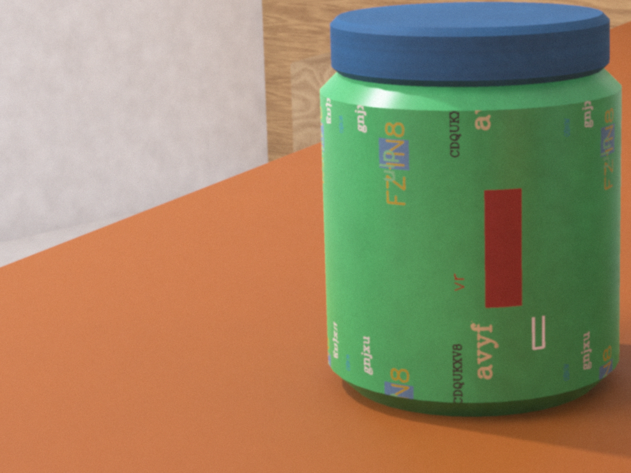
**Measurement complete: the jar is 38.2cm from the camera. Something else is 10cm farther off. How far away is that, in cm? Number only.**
48.2

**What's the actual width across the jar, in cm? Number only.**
7.6

